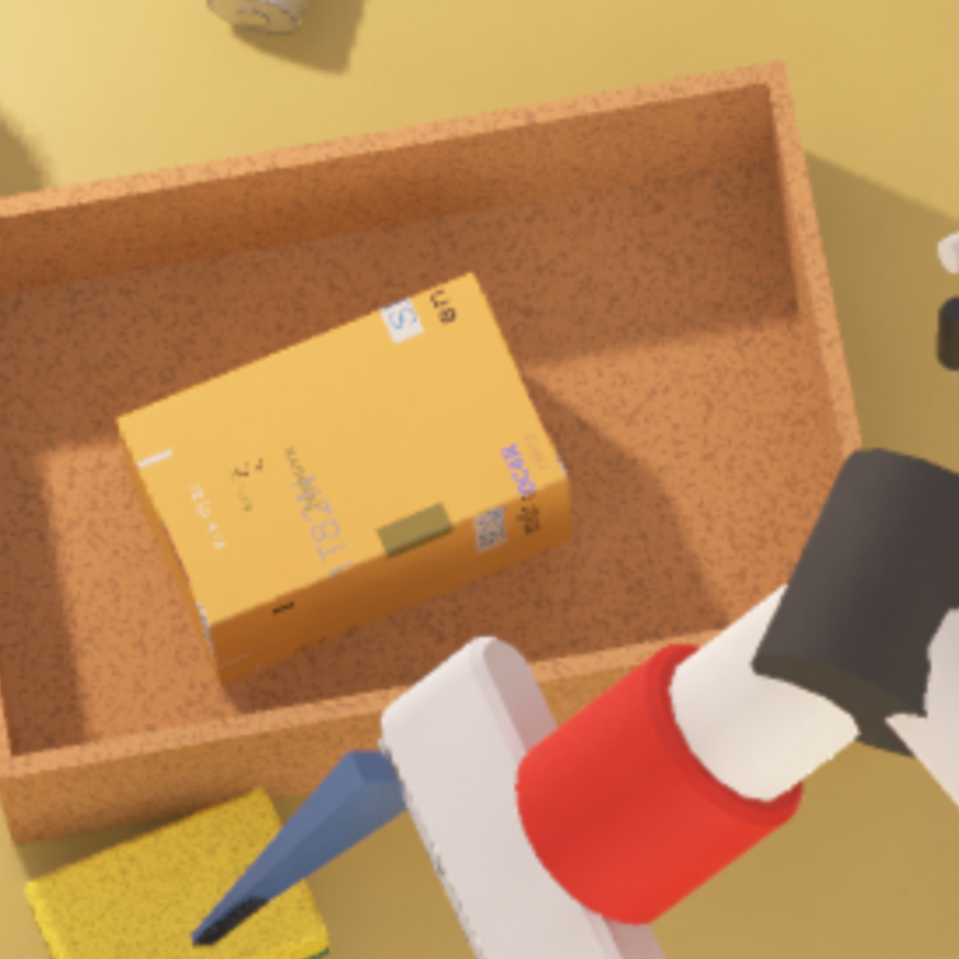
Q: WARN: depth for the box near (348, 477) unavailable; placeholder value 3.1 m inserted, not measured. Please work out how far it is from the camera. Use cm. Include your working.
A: Real size ≈ 13.2 cm
Opposite edges: (161, 555), (529, 402)
Size in the image = √((529 - 161)² + (555 - 402)²) = 399 px
Focal length ≈ 8730 px
Distance from the camera = focal length × real size / size in the image = 8730 × 13.2 / 399 = 288.8 cm
